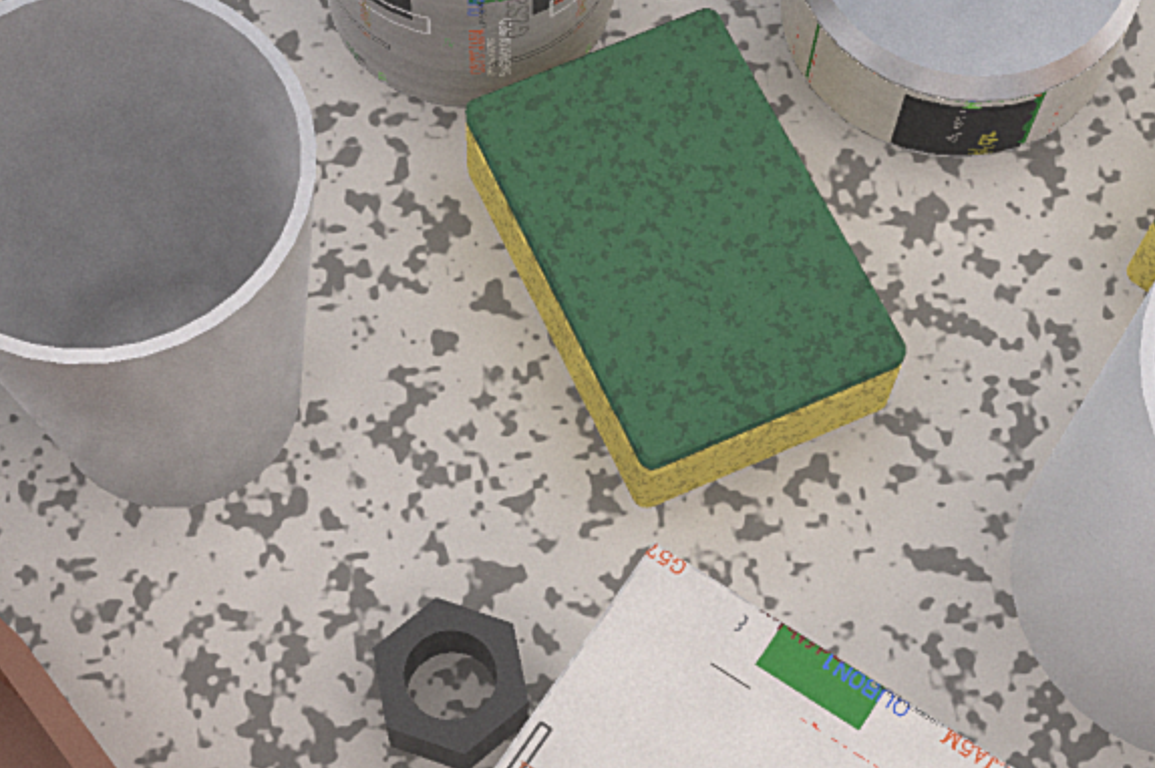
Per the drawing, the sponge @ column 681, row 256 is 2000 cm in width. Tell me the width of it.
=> About 7 cm, going by the photo. Is 2000 cm a typo?
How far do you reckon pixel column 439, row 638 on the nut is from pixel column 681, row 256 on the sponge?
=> Roughly 10 cm.
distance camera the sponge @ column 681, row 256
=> Roughly 51 cm.
